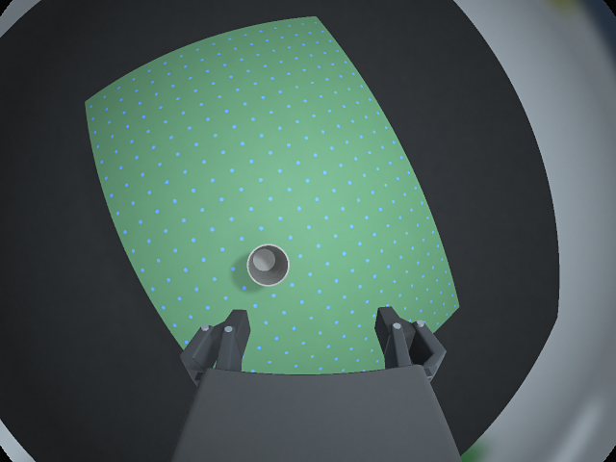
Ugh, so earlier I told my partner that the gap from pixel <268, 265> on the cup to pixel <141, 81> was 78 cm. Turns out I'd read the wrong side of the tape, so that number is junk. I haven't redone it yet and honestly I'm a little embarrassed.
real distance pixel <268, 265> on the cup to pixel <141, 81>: 59 cm
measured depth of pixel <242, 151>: 49 cm
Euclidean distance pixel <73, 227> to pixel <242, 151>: 129 cm
